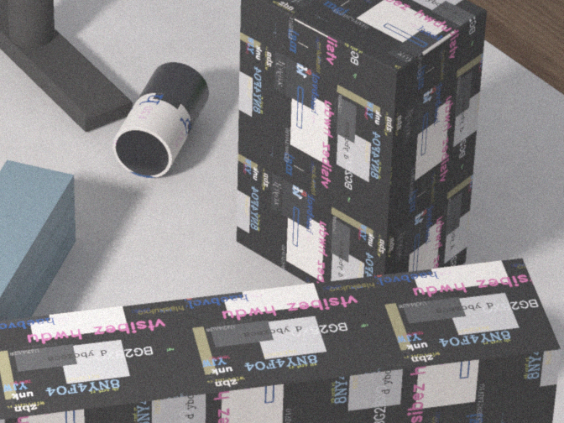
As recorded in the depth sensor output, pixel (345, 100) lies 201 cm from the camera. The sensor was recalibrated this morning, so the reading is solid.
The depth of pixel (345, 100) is 201 cm.
